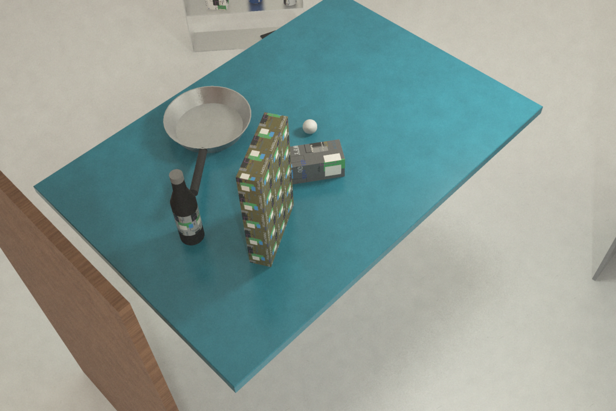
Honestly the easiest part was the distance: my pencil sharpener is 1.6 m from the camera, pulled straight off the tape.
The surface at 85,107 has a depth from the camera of 3.32 m.
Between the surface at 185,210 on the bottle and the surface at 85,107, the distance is 1.98 m.
